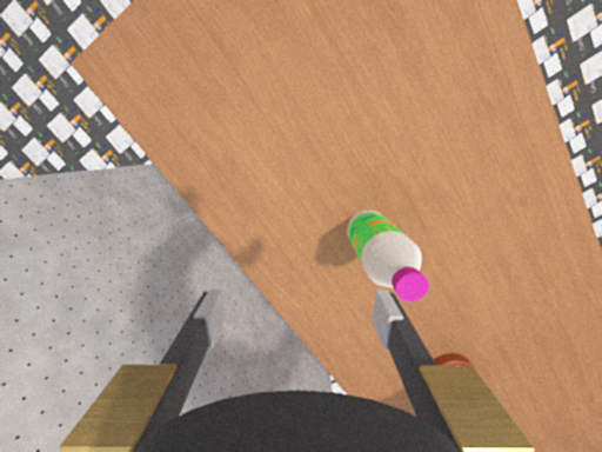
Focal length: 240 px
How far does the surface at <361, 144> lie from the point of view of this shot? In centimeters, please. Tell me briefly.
The camera sees the surface at <361, 144> at a depth of 34.5 centimeters.
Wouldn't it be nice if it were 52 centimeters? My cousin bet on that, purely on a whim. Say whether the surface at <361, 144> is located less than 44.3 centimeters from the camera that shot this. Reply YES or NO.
YES
